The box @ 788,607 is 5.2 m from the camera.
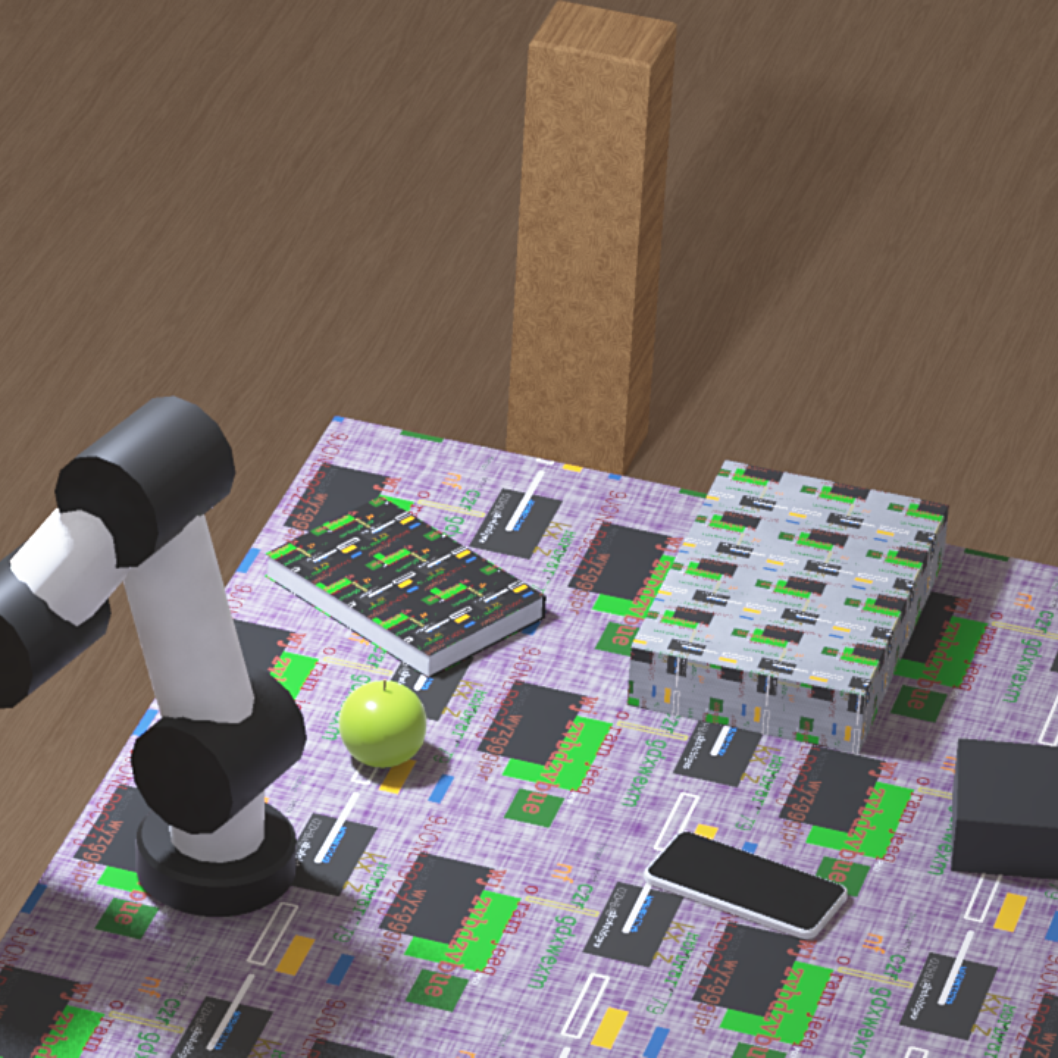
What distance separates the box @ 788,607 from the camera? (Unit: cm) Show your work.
Depth ≈ 520.0 cm (from the question)
Answer: 520.0 cm
